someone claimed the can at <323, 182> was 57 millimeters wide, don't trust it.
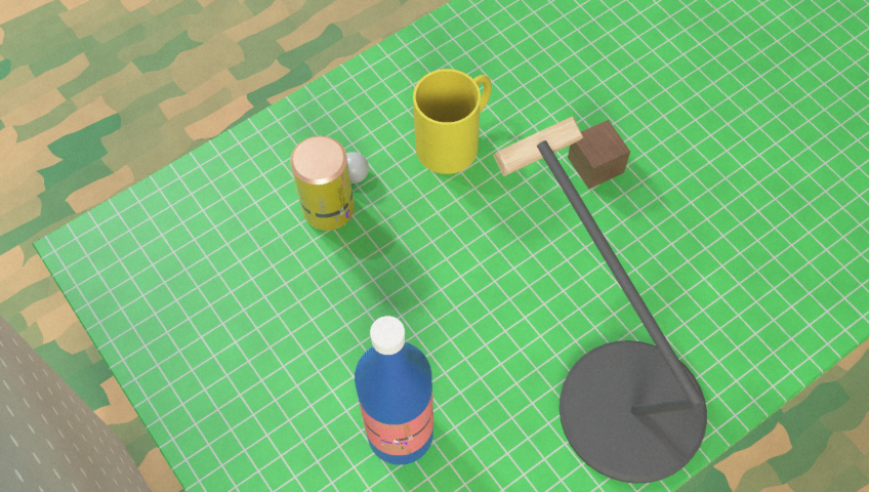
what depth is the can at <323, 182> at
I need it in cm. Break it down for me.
True size ≈ 6.2 cm
Edge pixels: (297, 189), (349, 176)
Apparent size = √((349 - 297)² + (189 - 176)²) = 54 px
Focal length ≈ 1040 px
Depth = focal length · true size / apparent size = 1040 · 6.2 / 54 = 119.4 cm
